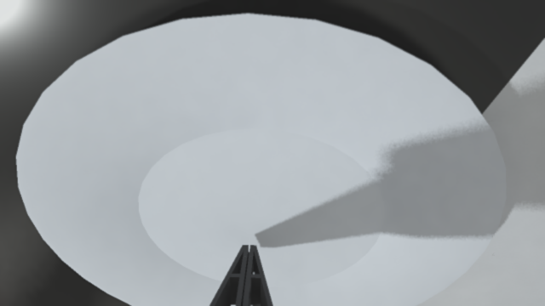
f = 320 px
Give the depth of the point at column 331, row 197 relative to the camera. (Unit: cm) 14.5
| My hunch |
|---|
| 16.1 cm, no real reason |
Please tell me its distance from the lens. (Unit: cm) 14.5
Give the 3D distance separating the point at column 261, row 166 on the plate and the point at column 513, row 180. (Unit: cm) 11
